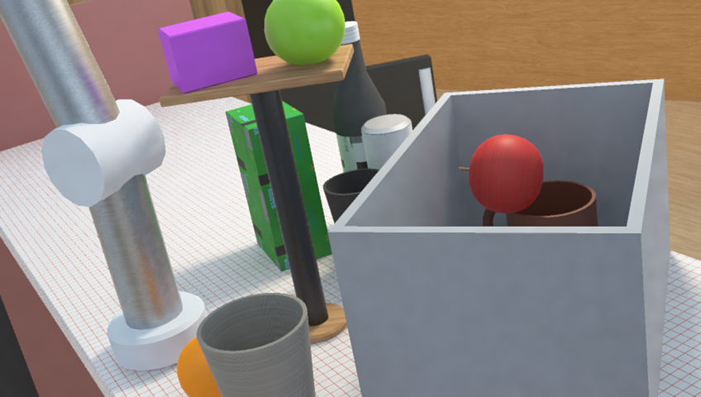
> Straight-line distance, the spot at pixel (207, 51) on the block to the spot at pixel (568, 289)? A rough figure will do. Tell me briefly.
Looks like 33 centimeters.
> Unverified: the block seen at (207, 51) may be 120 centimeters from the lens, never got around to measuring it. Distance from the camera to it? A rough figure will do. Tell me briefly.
Close to 66 centimeters.
